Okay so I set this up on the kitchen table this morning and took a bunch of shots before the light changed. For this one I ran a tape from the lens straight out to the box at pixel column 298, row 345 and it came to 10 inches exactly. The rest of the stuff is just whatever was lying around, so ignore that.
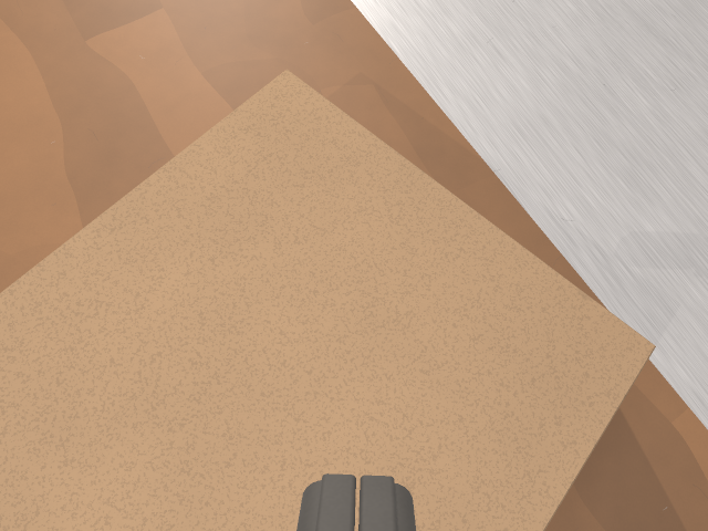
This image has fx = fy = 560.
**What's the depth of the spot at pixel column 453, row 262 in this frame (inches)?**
11 inches

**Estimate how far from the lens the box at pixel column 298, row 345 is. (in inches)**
10 inches

